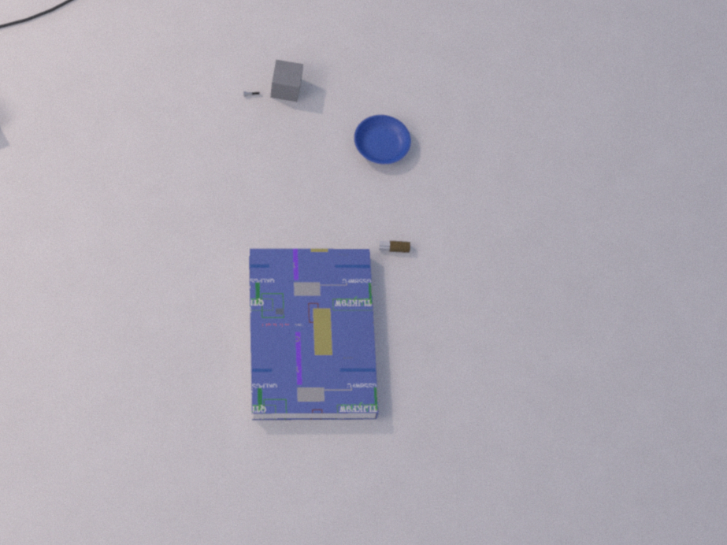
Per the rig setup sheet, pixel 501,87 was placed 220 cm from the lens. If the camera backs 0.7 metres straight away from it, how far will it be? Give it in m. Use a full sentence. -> It works out to 2.9 metres.
